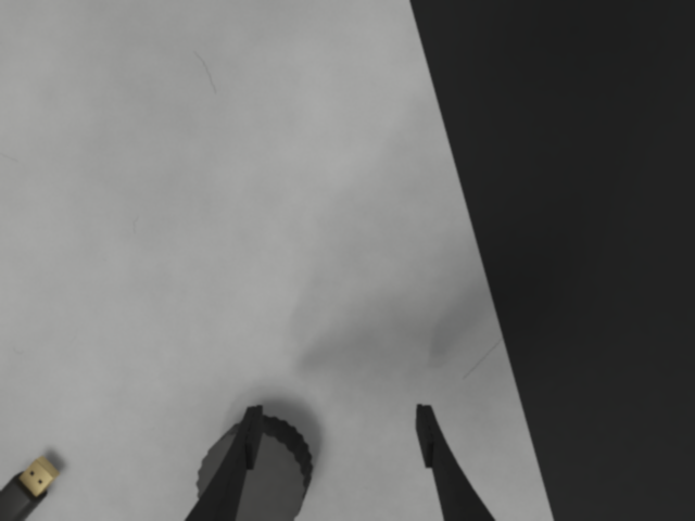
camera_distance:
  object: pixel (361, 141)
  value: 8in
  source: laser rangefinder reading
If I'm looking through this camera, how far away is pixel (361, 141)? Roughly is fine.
8in.

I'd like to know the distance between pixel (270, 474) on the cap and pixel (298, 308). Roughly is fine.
3in.

